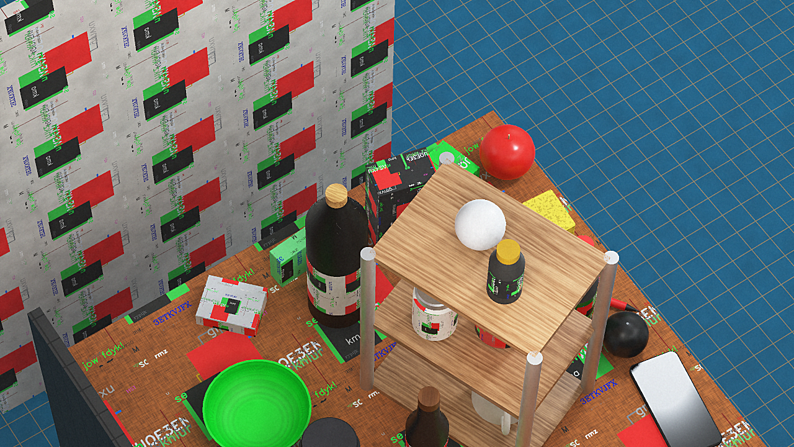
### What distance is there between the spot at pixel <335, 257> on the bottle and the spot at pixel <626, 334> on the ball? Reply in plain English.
Taking depth into account, the spot at pixel <335, 257> on the bottle and the spot at pixel <626, 334> on the ball are 0.44 meters apart.

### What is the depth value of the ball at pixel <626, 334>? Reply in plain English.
The z-distance from the camera to the ball at pixel <626, 334> is 3.44 meters.

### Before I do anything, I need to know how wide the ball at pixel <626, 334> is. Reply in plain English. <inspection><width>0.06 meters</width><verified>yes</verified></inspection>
Edge to edge, the ball at pixel <626, 334> spans 0.06 meters.

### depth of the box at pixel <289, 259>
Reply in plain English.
The range from the camera to the box at pixel <289, 259> is 3.36 meters.

